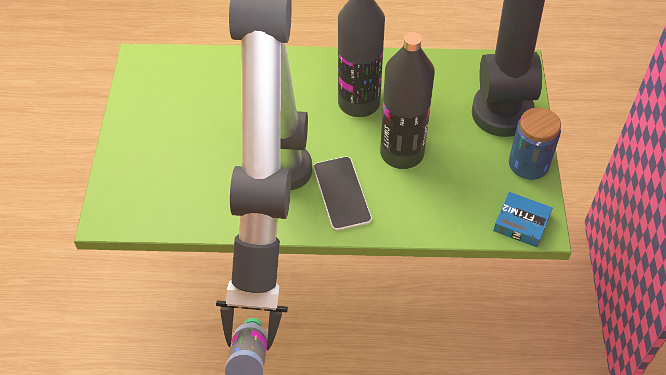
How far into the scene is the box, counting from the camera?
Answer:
Around 1.61m
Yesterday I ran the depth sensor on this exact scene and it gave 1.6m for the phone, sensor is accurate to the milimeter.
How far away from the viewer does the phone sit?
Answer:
1.6m
